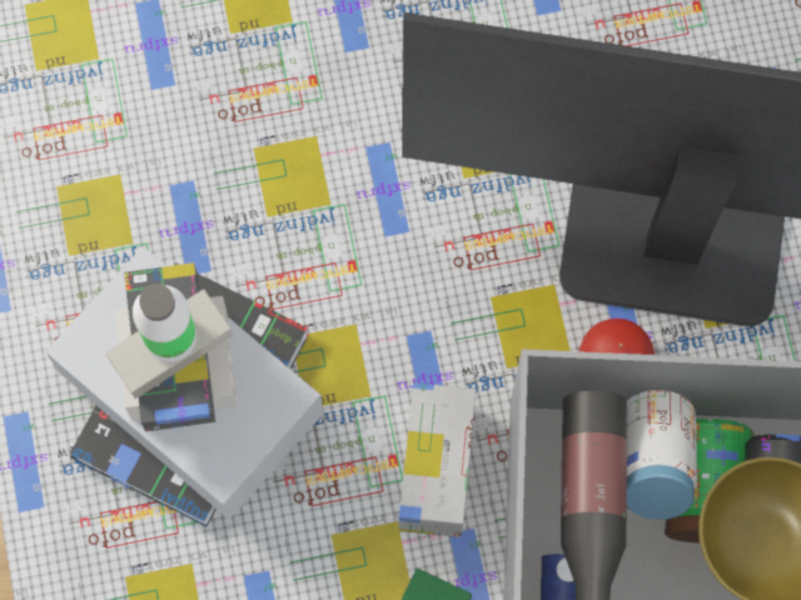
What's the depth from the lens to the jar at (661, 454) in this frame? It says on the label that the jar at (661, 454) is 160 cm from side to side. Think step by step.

160 cm can't be right, so I'll go by the picture.
Physical span: about 6.5 cm
Opposite edges: (627, 455), (696, 455)
Span in pixels = 696 - 627 = 69 px
Focal length: about 2230 px
Depth = focal length * physical span / span in pixels = 2230 * 6.5 / 69 = 210.1 cm
